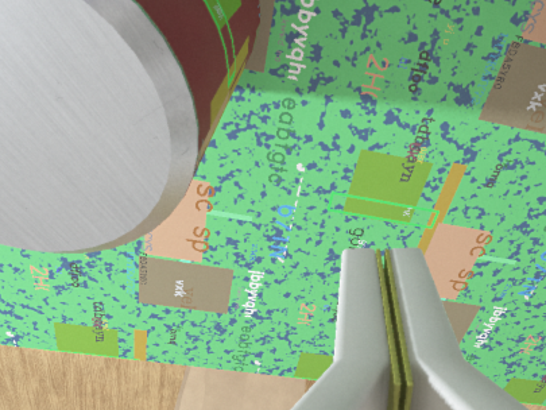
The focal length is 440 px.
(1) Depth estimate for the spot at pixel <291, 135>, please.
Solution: 0.215 metres
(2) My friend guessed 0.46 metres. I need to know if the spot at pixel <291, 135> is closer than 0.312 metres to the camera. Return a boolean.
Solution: true
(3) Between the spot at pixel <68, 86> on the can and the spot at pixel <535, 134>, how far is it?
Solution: 0.205 metres
